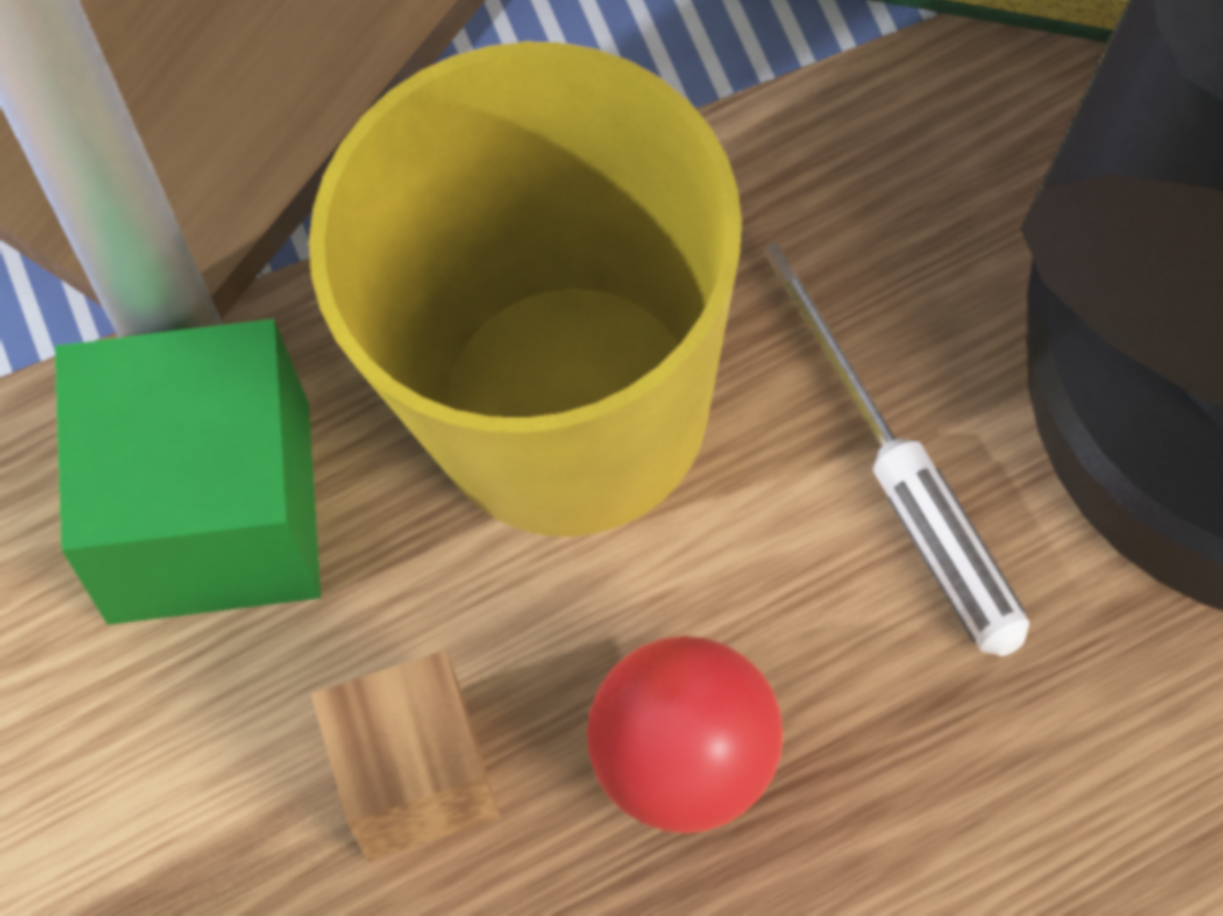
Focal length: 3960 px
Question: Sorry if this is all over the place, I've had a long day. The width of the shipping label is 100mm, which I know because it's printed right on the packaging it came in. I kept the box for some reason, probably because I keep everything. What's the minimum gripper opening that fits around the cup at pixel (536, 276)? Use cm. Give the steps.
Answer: Distance ≈ 77.5 cm
Edges: (392, 409), (714, 136)
Size in pixels = √((714 - 392)² + (409 - 136)²) = 422 px
Physical size = distance · size in pixels / focal length = 77.5 · 422 / 3960 = 8.3 cm
